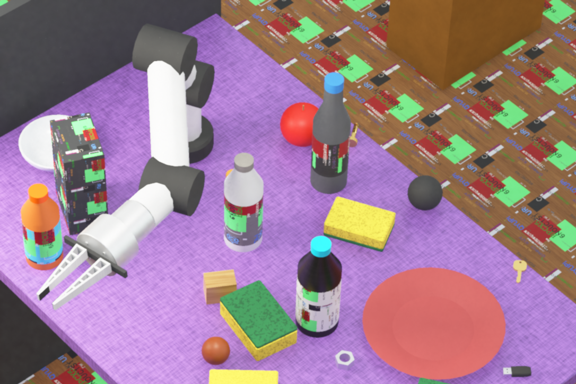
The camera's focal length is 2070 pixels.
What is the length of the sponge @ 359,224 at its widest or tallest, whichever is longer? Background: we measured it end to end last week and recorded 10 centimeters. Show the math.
Real size = 10.0 cm (your figure)
So the length is 10.0 cm.
